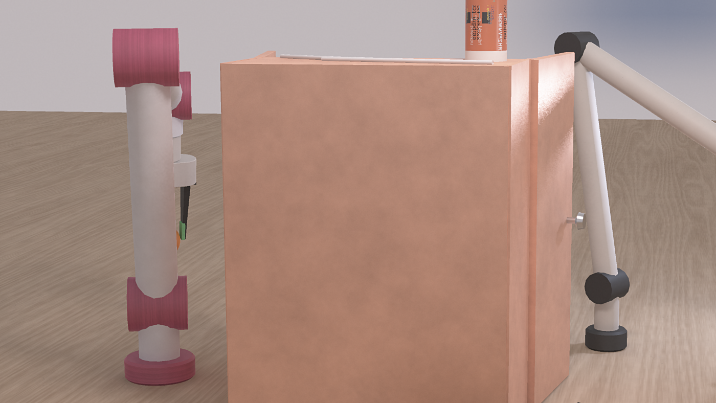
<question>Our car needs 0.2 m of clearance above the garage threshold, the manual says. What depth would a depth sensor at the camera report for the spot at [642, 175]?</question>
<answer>4.53 m</answer>
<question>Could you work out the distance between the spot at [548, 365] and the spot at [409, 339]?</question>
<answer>0.31 m</answer>
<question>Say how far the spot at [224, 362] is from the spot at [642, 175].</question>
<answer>2.53 m</answer>
